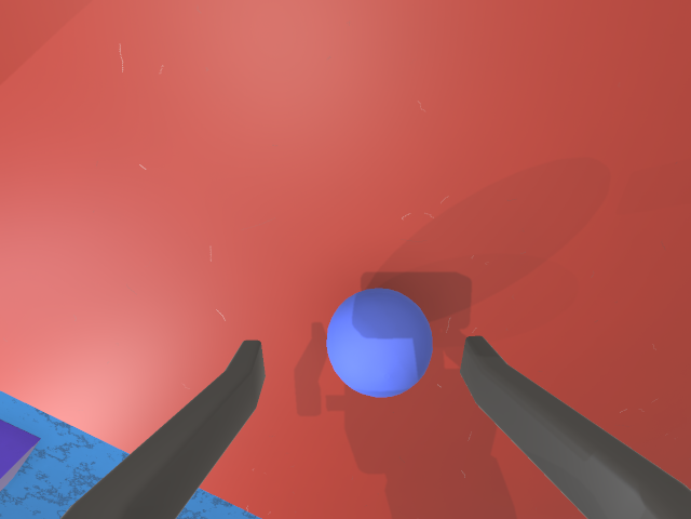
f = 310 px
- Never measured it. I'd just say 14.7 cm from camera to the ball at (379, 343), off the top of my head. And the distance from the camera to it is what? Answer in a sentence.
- The range from the camera to the ball at (379, 343) is 16.7 cm.
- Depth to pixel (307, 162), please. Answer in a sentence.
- The distance between the lens and pixel (307, 162) is 19.3 cm.
